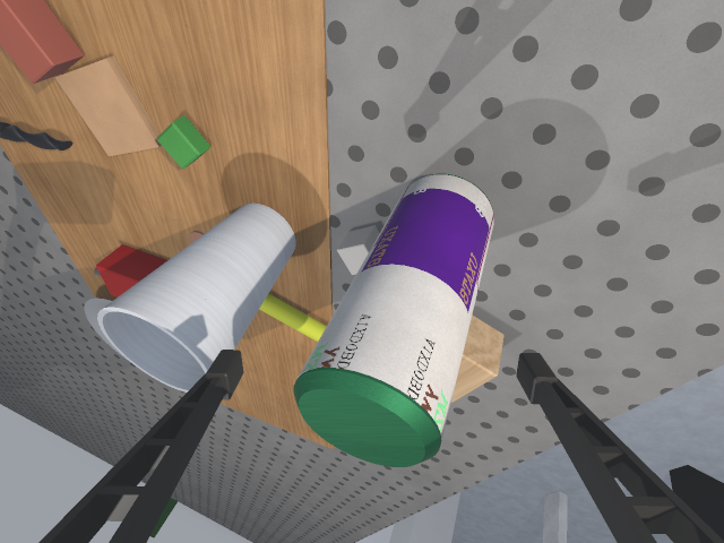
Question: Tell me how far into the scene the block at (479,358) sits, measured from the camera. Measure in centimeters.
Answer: 24.8

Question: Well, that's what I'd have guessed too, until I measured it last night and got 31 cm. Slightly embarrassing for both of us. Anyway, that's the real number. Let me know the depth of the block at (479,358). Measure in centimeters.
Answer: 31

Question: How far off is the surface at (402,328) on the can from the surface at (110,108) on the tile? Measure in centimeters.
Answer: 30.6

